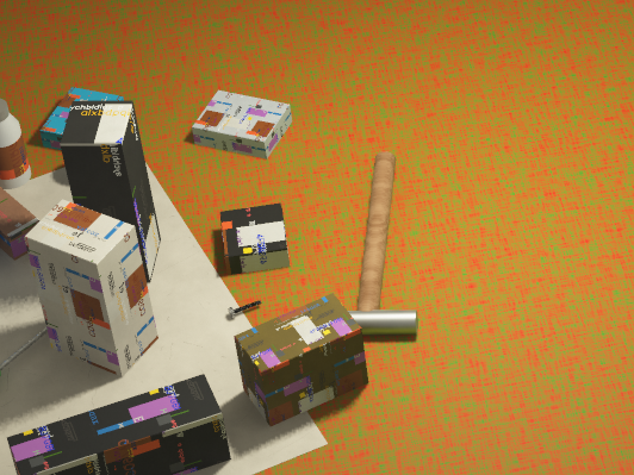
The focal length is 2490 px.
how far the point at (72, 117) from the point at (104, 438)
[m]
0.38 metres

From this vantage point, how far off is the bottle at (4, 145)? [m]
2.92 metres

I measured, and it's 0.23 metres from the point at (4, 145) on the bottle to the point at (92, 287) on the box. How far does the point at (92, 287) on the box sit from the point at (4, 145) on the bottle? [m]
0.23 metres

